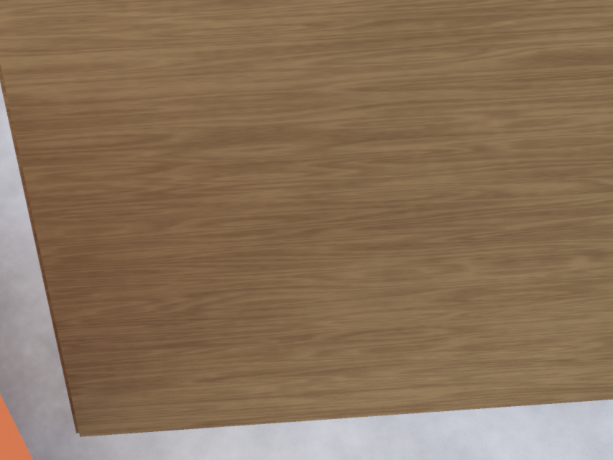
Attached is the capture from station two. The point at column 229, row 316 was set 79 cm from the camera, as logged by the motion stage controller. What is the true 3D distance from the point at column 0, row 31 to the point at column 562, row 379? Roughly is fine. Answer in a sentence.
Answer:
A string stretched from the point at column 0, row 31 to the point at column 562, row 379 would measure 41 cm.
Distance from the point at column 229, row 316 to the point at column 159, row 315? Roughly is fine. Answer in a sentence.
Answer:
The 3D distance between the point at column 159, row 315 and the point at column 229, row 316 comes to 4 cm.
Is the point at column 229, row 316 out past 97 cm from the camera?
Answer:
no
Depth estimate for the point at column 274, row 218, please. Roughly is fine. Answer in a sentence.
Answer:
The range from the camera to the point at column 274, row 218 is 73 cm.
